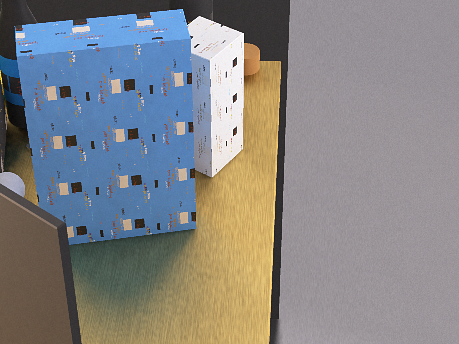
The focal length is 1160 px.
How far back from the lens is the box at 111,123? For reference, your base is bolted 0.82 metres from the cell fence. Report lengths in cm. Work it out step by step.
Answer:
Physical span: about 18.5 cm
Edges: (28, 136), (193, 120)
Span in pixels = sqrt((193 - 28)^2 + (136 - 120)^2) = 166 px
Depth = focal length * physical span / span in pixels = 1160 * 18.5 / 166 = 129.3 cm
